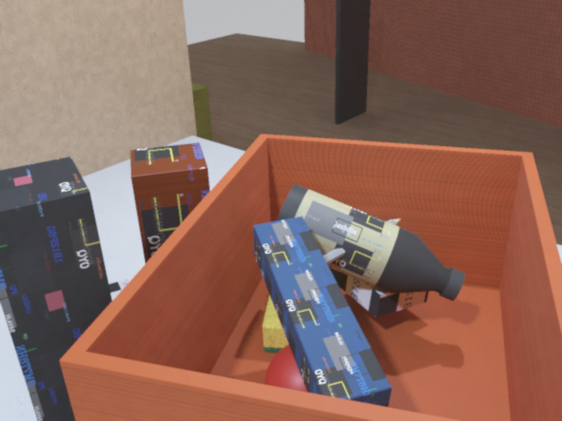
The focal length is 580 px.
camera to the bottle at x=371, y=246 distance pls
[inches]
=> 21.3 in
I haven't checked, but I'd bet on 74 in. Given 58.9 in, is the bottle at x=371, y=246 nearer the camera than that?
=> Yes
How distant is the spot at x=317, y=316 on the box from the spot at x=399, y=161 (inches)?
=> 10.7 in
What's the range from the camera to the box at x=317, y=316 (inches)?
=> 16.9 in
